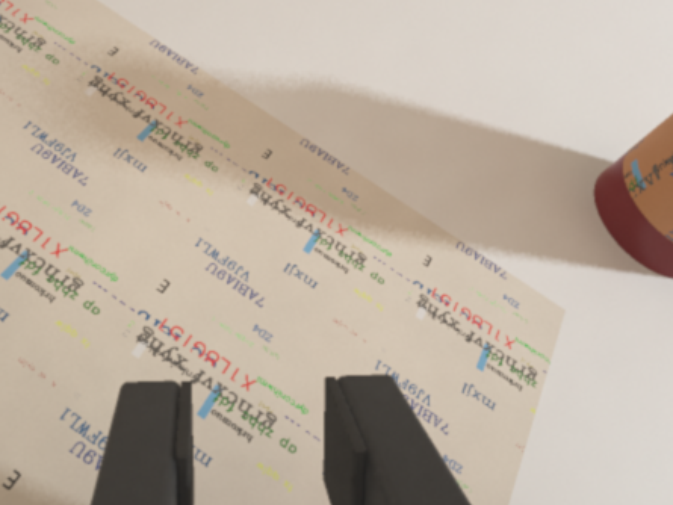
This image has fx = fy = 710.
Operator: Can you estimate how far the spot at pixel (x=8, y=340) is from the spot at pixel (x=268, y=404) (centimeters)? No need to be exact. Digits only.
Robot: 7
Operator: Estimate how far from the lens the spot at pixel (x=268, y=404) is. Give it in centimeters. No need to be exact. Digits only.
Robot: 18
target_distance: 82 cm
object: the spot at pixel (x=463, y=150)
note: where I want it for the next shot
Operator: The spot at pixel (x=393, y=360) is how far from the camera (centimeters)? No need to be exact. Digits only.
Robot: 20
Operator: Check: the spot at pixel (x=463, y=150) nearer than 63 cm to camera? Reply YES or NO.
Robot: YES
